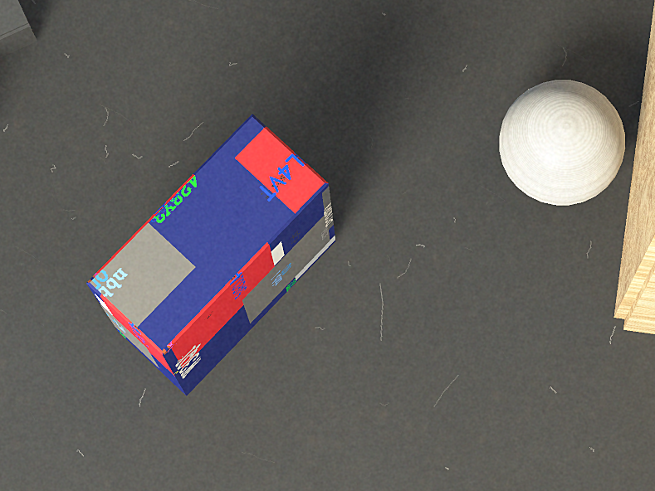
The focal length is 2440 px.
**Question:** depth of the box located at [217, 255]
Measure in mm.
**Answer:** 700 mm

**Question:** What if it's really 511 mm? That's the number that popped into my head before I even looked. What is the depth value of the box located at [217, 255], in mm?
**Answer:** 700 mm

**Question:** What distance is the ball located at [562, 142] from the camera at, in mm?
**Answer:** 749 mm

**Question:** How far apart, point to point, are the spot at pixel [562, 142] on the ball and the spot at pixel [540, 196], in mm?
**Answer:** 22 mm

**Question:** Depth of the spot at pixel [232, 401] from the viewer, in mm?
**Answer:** 775 mm

